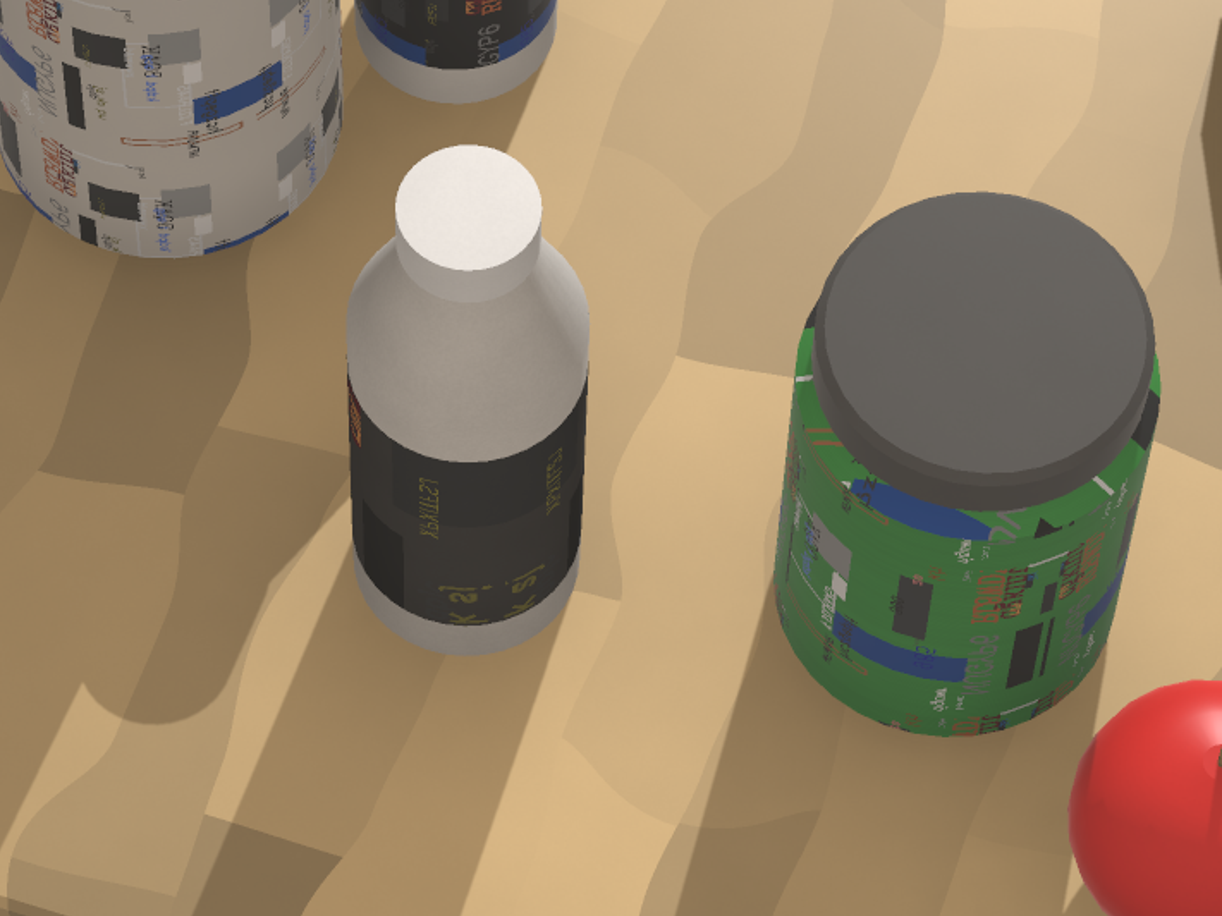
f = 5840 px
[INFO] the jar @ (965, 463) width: 0.08 m
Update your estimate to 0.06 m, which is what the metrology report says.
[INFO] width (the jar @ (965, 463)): 0.06 m
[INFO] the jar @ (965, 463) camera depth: 0.96 m
